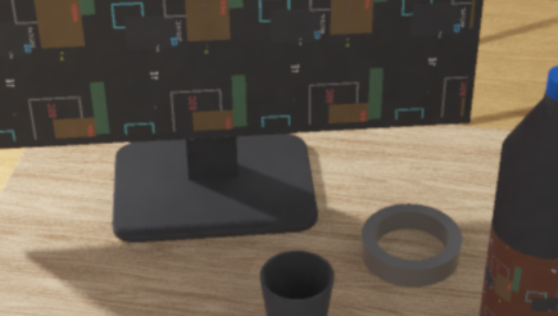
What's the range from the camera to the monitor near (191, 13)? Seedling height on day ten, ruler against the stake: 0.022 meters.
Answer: Measured from the camera, the monitor near (191, 13) is 1.167 meters away.
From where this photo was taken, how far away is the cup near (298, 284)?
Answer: In camera coordinates, the cup near (298, 284) has a depth of 1.107 meters.
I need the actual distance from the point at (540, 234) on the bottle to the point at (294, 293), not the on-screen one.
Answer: A string stretched from the point at (540, 234) on the bottle to the point at (294, 293) would measure 0.257 meters.
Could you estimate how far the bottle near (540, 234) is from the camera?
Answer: In camera coordinates, the bottle near (540, 234) has a depth of 0.969 meters.
